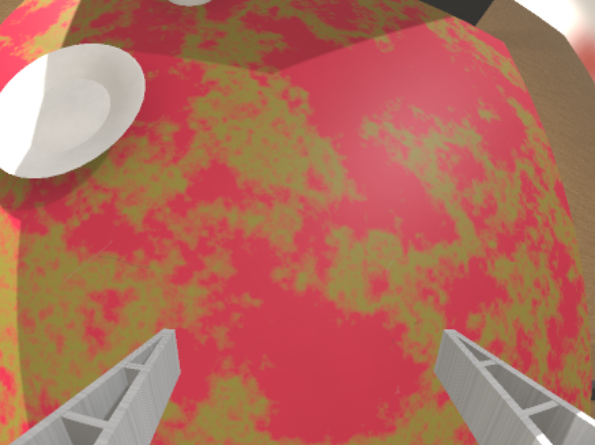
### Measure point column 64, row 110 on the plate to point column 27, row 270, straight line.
132 millimeters

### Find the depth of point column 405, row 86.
330 millimeters

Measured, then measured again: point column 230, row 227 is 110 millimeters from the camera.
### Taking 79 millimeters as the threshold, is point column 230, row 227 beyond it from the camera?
yes

